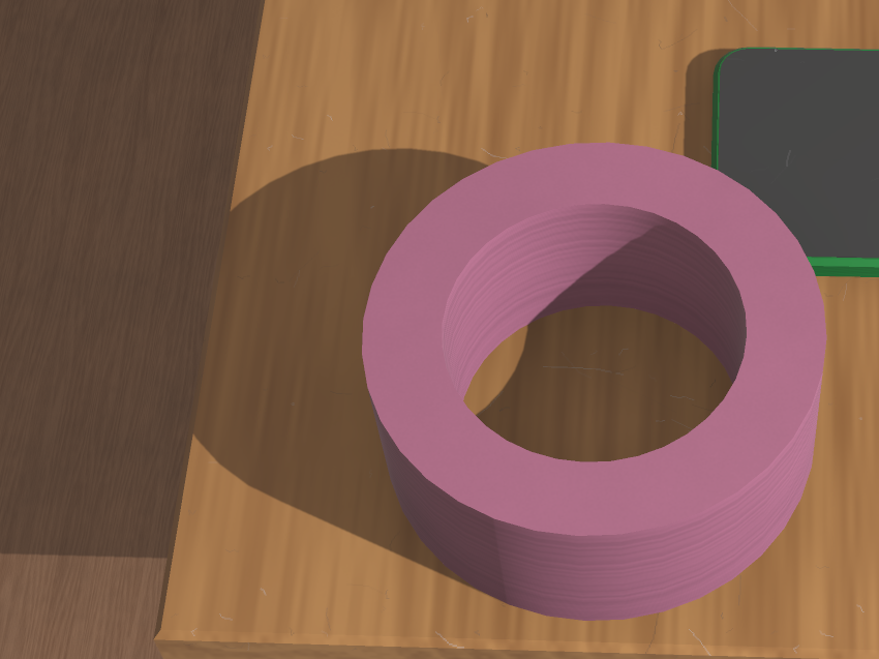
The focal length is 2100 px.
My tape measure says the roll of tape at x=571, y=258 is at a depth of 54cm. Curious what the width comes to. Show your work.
Distance ≈ 54.0 cm, as given
Endpoints: (362, 354), (818, 407)
Span in the image = √((818 - 362)² + (407 - 354)²) = 459 px
Actual span = distance · span in the image / focal length = 54.0 · 459 / 2100 = 11.8 cm
